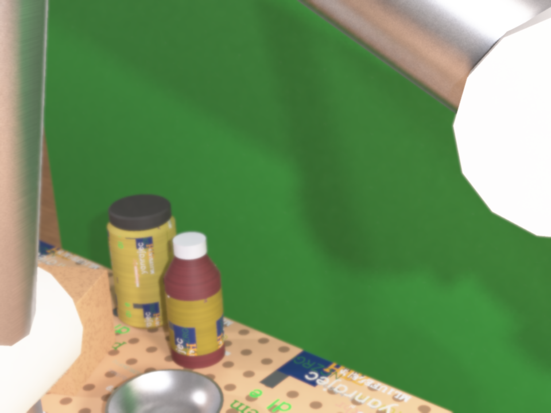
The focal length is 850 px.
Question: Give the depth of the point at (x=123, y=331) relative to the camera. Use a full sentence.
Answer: The z-distance from the camera to the point at (x=123, y=331) is 873 mm.

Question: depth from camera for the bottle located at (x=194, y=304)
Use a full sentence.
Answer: Relative to the camera, the bottle located at (x=194, y=304) sits at a depth of 779 mm.

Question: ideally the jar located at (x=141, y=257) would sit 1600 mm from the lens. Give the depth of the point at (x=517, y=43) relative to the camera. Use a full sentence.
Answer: The z-distance from the camera to the point at (x=517, y=43) is 346 mm.

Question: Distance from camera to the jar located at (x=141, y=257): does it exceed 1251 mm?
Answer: No

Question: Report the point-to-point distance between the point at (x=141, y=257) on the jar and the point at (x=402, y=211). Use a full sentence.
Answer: Measured in 3D, the distance from the point at (x=141, y=257) on the jar to the point at (x=402, y=211) is 270 mm.

